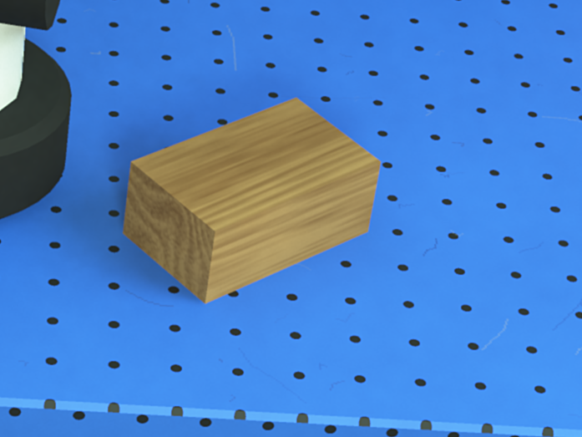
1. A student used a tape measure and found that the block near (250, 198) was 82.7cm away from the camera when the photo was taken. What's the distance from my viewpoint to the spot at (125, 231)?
85.2cm from the camera.
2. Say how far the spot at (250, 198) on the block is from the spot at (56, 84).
Straight line: 8.6cm.
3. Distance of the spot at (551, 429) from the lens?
It's 80cm away.
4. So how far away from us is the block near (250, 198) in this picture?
It's 82.7cm away.
